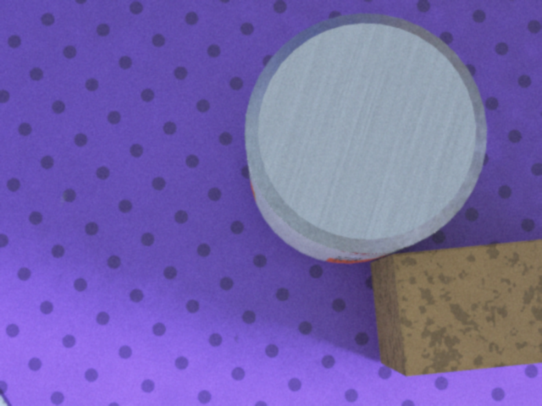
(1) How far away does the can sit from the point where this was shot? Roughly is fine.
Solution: Approximately 0.4 metres
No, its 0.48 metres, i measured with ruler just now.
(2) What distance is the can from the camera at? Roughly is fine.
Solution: 0.48 metres
